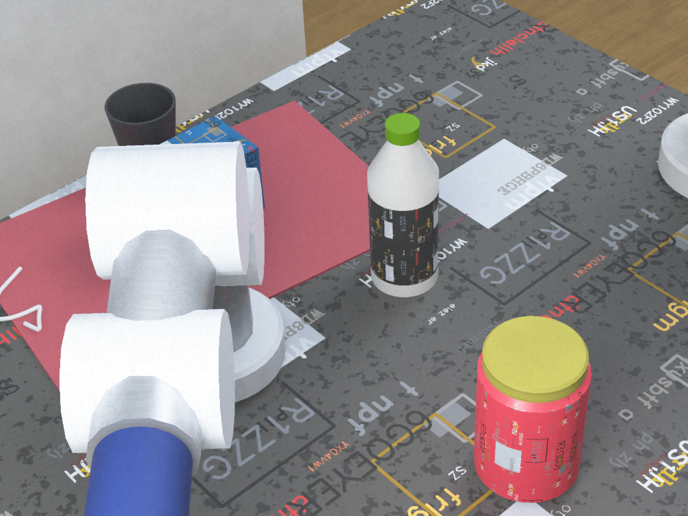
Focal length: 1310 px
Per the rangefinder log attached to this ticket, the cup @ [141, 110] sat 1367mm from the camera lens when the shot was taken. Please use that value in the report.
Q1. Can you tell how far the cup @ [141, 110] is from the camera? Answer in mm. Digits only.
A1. 1367

